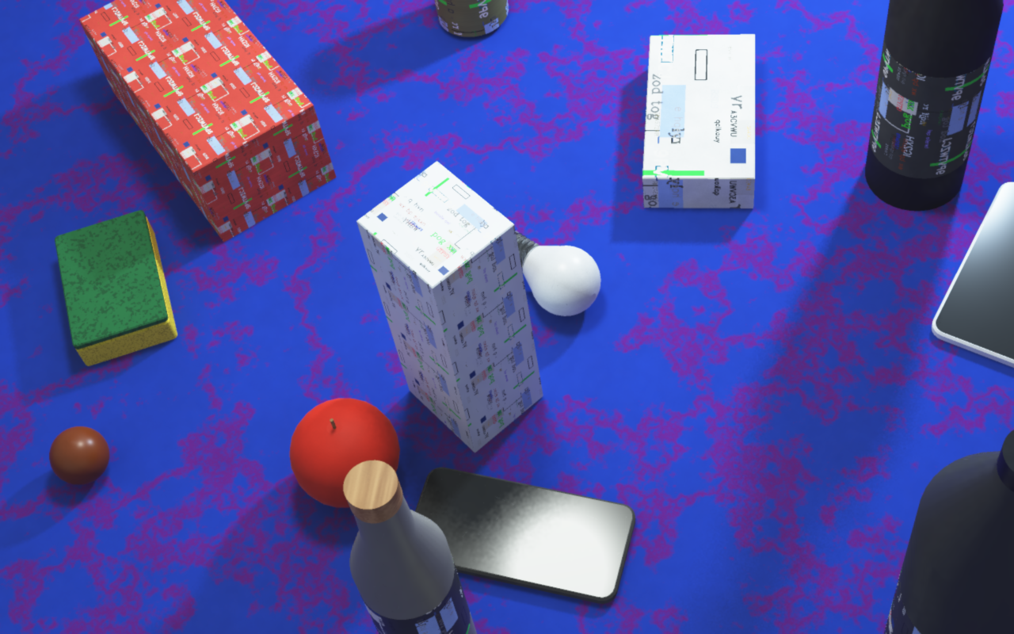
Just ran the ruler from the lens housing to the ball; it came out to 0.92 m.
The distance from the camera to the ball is 0.92 m.
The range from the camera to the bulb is 0.95 m.
